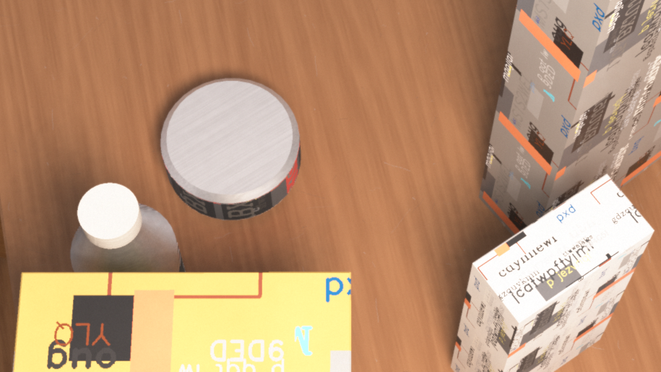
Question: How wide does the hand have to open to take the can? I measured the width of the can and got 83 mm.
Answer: According to the information above, 83 mm.

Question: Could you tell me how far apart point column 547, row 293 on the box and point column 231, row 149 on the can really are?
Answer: I get 261 mm.

